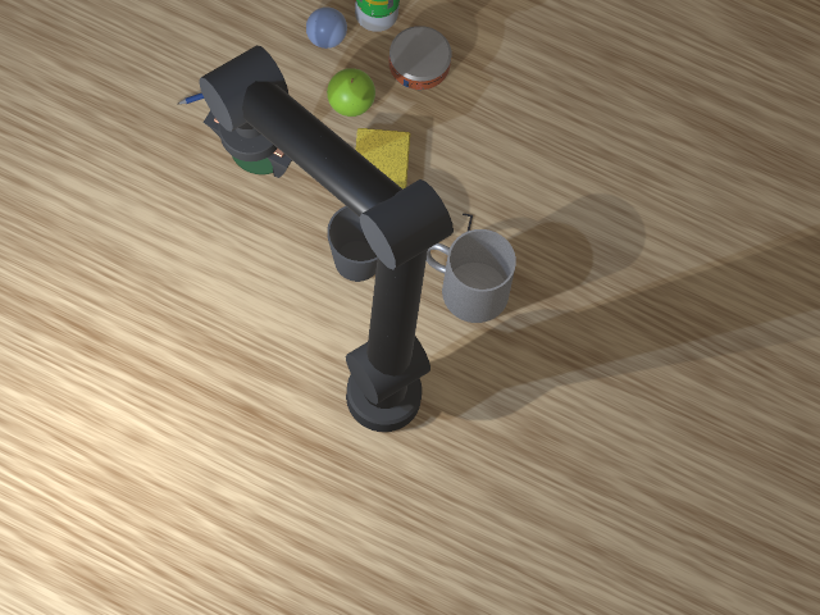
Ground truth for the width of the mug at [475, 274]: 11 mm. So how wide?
Roughly 11 centimeters. The 11 mm figure must have the wrong number or unit.
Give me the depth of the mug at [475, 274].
438 centimeters
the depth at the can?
448 centimeters
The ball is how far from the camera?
447 centimeters
